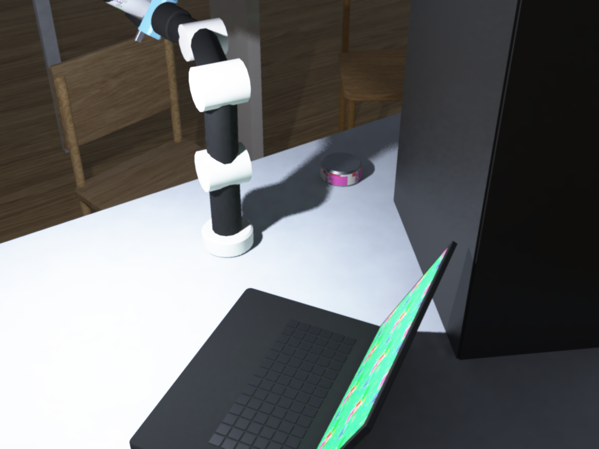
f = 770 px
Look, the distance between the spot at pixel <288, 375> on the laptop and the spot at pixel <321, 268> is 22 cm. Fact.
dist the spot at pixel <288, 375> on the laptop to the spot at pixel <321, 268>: 22 cm
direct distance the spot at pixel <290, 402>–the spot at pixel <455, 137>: 36 cm
